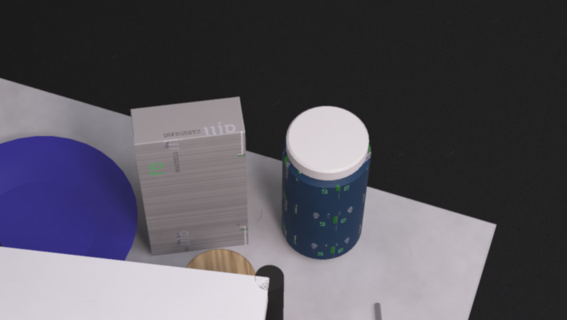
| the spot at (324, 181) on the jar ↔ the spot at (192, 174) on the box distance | 113 mm. |
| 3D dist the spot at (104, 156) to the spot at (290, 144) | 233 mm. |
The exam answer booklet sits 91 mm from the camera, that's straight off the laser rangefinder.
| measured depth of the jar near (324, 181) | 1004 mm. |
